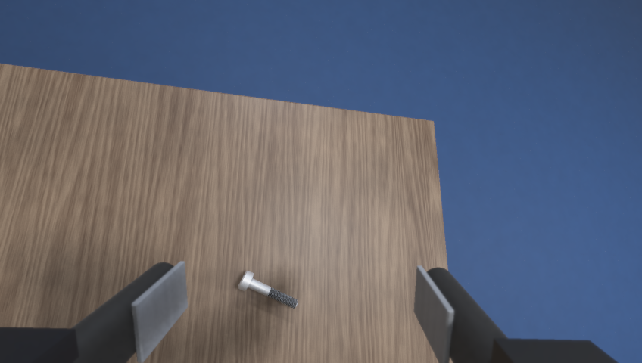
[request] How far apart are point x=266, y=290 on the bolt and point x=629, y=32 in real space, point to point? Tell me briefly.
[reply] Close to 261.2 cm.
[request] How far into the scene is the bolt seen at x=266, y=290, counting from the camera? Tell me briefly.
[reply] The bolt seen at x=266, y=290 sits about 23.5 cm away.
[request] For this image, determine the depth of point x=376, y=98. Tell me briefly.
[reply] 118.3 cm, roughly.
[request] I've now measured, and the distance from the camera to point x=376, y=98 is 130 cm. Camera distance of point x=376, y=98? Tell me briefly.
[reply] No need to estimate: it's 130 cm.
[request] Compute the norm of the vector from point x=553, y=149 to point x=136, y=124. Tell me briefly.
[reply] I get 183 cm.
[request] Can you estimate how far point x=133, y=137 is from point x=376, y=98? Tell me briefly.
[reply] 115.7 cm
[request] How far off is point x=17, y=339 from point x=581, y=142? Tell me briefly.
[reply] Straight line: 210 cm.
